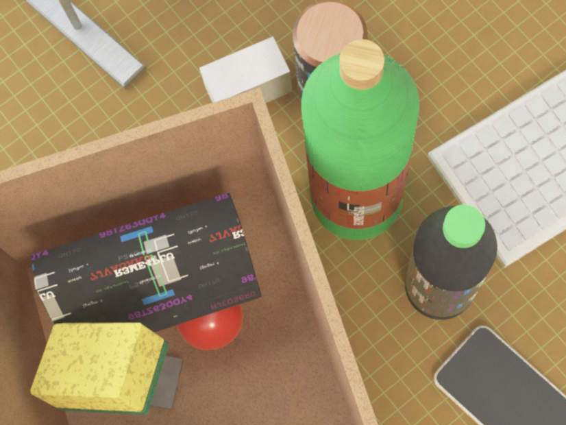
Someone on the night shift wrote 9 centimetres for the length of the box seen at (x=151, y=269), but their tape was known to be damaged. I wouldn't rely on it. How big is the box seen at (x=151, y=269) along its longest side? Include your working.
Depth ≈ 86.1 cm
Edge pixels: (45, 308), (246, 244)
Size in pixels = √((246 - 45)² + (308 - 244)²) = 211 px
Focal length ≈ 1070 px
True size = depth × size in pixels / focal length = 86.1 × 211 / 1070 = 17.0 cm
